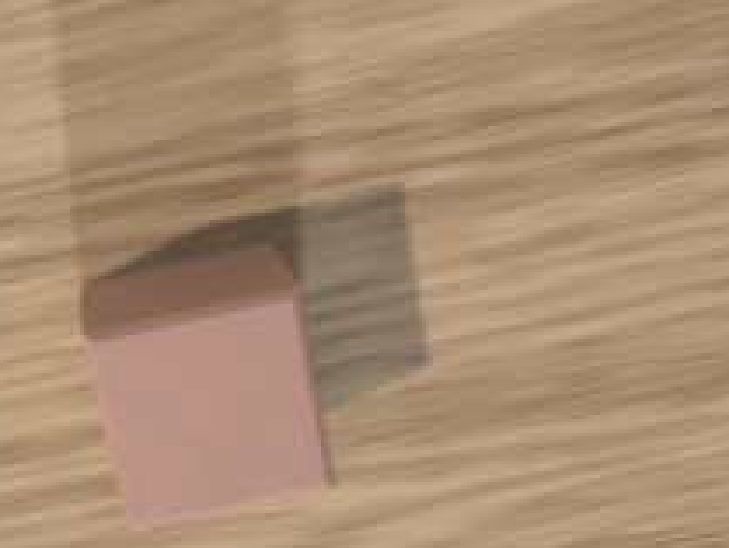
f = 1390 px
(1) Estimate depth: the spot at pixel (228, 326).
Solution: 189 millimetres
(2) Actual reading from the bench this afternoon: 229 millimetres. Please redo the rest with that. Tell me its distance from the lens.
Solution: 229 millimetres
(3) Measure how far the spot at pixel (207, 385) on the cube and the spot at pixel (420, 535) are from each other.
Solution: 74 millimetres
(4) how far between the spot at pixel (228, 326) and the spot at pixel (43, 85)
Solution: 59 millimetres
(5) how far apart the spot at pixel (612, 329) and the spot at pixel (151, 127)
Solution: 97 millimetres
